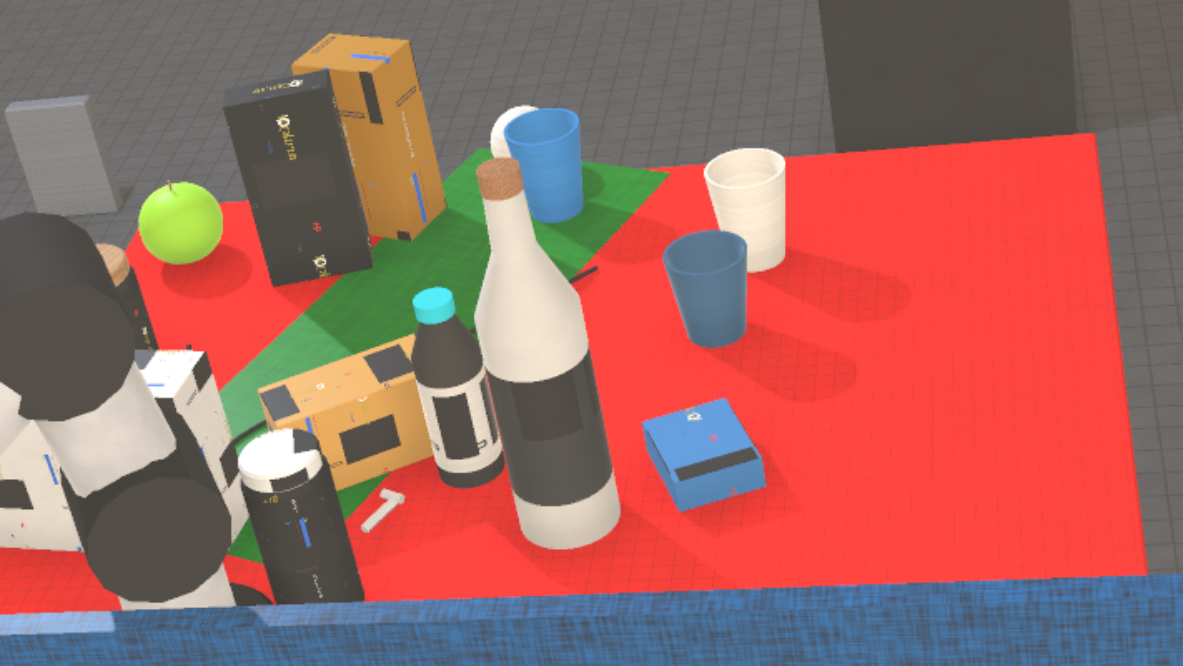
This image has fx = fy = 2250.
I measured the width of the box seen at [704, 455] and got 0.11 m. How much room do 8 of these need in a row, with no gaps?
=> 0.88 m
